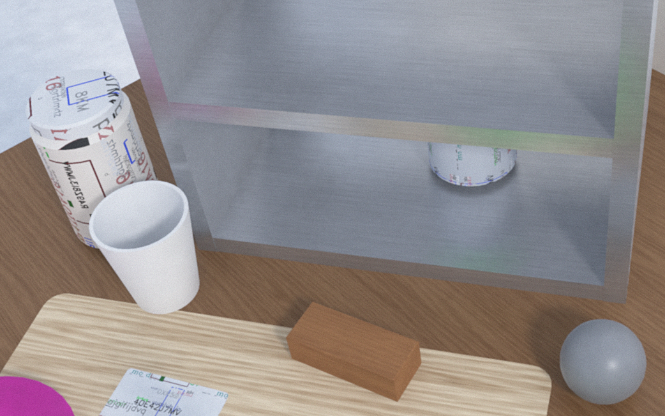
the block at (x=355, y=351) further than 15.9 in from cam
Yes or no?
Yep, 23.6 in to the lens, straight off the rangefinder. Yes
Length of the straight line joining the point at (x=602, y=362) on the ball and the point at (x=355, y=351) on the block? 5.7 in
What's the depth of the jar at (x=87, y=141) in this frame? 25.7 in
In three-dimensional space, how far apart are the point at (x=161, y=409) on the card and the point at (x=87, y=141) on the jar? 7.1 in
